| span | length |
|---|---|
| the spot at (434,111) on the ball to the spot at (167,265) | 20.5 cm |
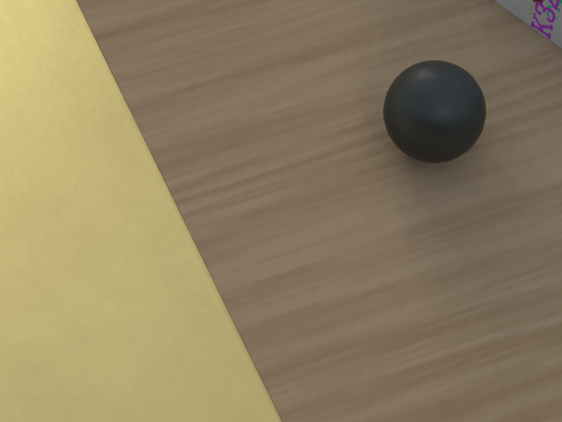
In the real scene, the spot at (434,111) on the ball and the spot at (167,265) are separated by 20.5 cm, point to point.
